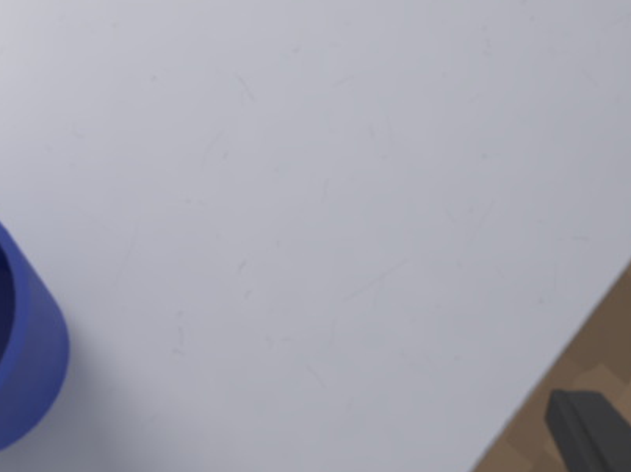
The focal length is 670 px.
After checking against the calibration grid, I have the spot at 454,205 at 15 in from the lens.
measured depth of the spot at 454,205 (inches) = 15
